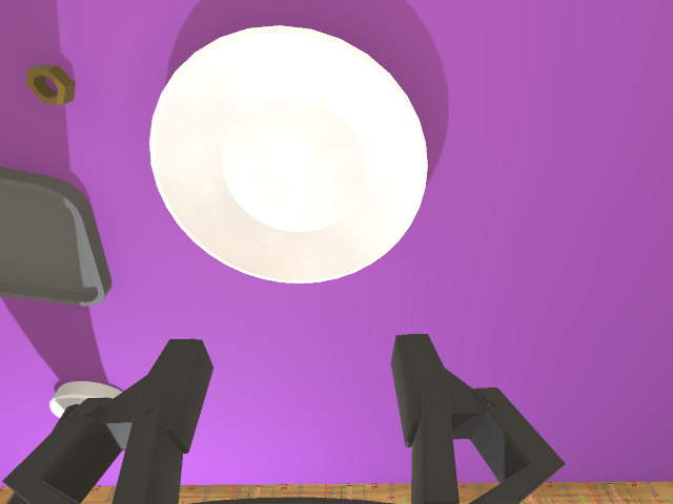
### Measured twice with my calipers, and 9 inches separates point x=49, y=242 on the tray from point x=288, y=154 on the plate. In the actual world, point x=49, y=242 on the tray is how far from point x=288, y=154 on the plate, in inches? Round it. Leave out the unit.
9

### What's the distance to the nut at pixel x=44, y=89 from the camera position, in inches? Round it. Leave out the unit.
8

